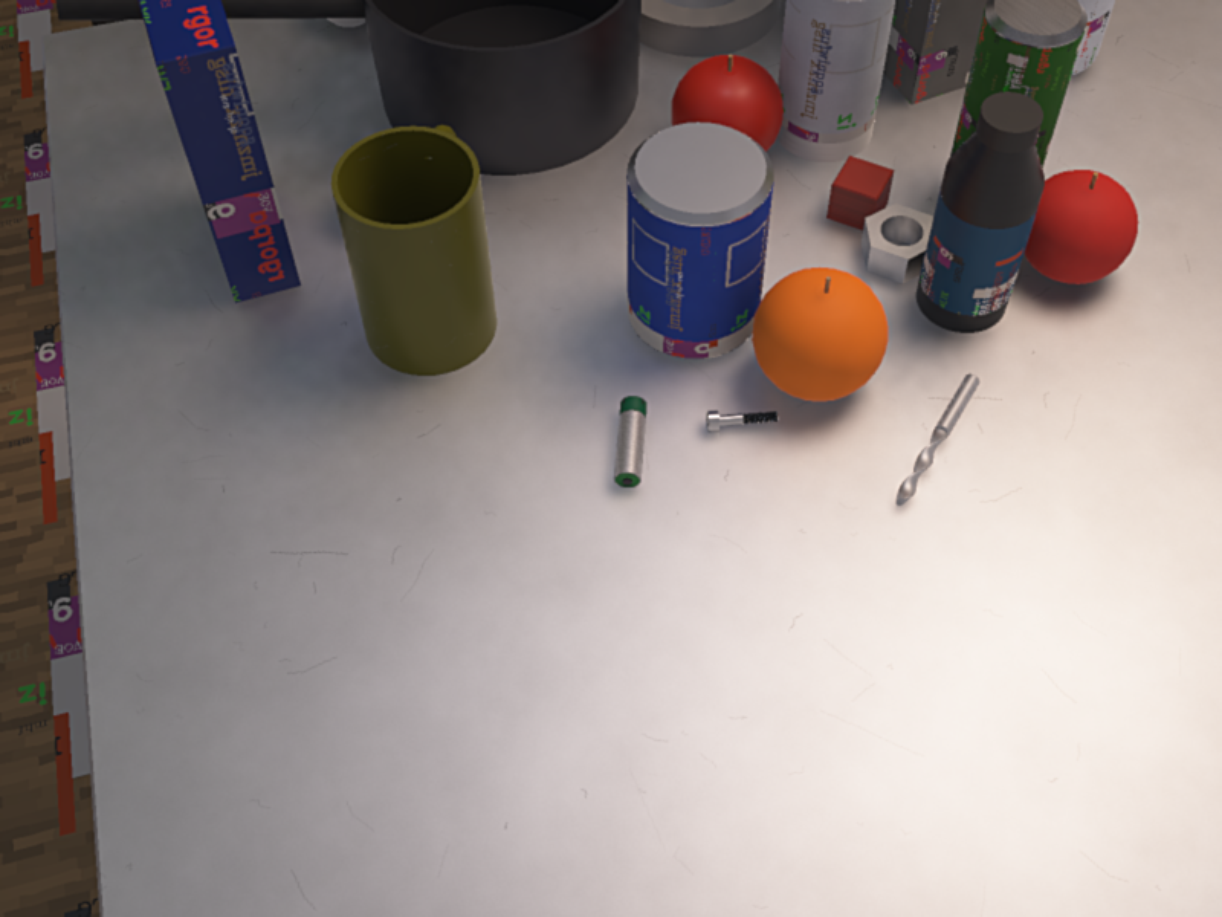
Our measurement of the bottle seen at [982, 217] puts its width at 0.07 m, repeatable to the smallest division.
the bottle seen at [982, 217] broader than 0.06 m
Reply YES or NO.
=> YES
